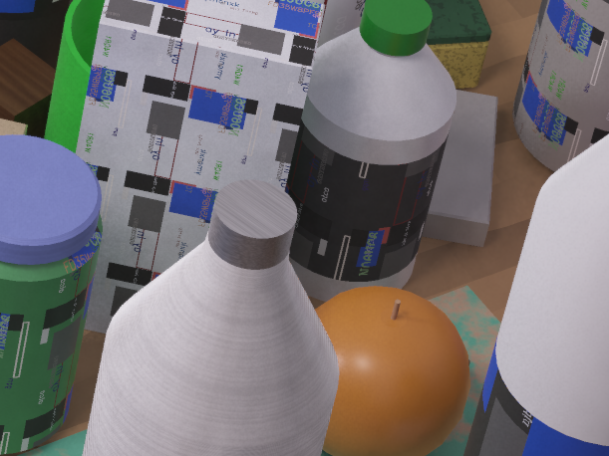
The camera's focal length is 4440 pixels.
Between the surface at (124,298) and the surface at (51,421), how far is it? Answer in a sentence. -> The distance from the surface at (51,421) to the surface at (124,298) is 8 cm.
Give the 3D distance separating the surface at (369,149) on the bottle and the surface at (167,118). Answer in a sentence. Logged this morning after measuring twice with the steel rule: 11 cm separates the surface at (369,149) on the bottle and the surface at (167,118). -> The direct distance between the surface at (369,149) on the bottle and the surface at (167,118) works out to 11 cm.
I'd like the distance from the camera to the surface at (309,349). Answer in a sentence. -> In camera coordinates, the surface at (309,349) has a depth of 165 cm.
